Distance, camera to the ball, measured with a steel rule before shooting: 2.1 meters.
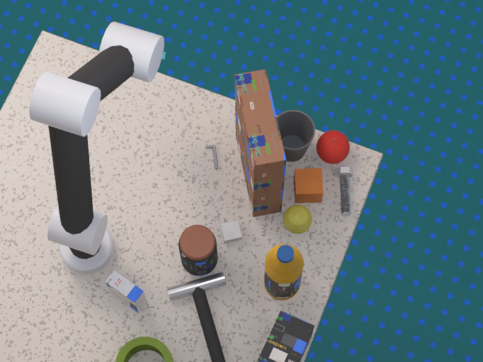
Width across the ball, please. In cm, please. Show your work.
Distance ~ 210.0 cm, as given
Edges: (287, 208), (307, 229)
Size in pixels = sqrt((307 - 287)**2 + (229 - 208)**2) = 29 px
Focal length ~ 1090 px
Physical size = distance * size in pixels / focal length = 210.0 * 29 / 1090 = 5.6 cm
